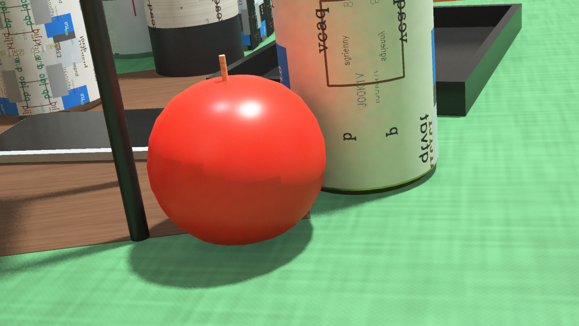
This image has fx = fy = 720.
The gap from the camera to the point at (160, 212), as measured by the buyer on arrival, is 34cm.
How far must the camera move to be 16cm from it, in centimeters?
18
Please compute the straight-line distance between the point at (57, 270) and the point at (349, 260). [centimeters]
12.1
